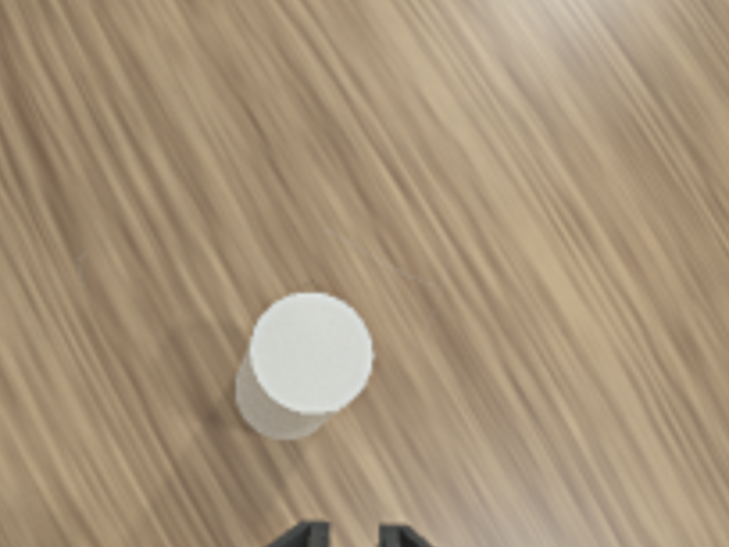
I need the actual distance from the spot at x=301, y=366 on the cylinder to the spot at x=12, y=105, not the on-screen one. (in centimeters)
13.2 centimetres
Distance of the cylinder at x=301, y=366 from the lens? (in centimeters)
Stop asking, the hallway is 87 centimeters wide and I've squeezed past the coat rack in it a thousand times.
19.2 centimetres
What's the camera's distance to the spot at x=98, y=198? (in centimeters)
24.4 centimetres
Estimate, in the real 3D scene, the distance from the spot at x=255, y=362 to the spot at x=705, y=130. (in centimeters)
20.5 centimetres
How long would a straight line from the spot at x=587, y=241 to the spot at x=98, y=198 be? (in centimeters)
15.5 centimetres
